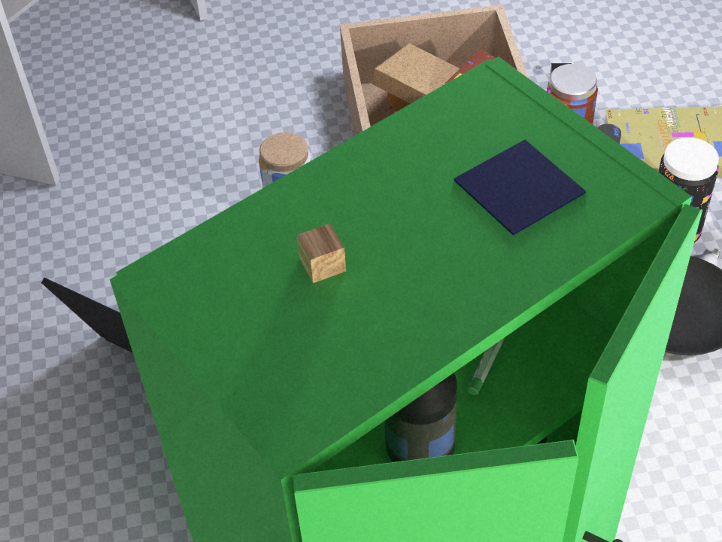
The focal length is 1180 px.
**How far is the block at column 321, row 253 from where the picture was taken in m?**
0.856

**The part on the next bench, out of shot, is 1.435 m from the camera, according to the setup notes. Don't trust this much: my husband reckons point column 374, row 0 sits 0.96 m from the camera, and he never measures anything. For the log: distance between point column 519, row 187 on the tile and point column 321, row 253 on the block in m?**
0.176

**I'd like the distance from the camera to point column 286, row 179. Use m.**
0.943

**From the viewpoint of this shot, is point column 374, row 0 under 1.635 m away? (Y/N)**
N

